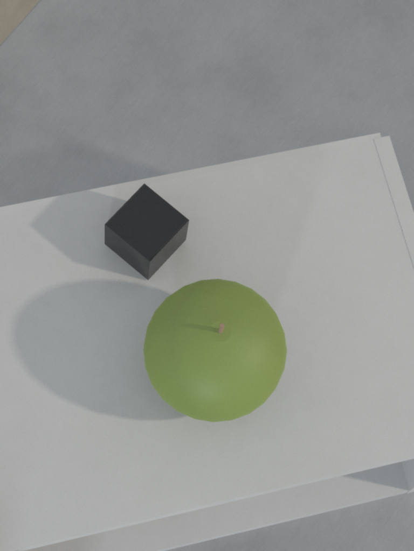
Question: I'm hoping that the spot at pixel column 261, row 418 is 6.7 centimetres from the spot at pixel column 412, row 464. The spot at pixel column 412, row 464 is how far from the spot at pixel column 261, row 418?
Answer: About 17.5 centimetres apart.

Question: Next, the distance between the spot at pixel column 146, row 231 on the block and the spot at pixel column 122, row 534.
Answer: I'd say 23.9 centimetres.

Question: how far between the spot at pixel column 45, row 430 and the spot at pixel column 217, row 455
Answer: approx 9.9 centimetres

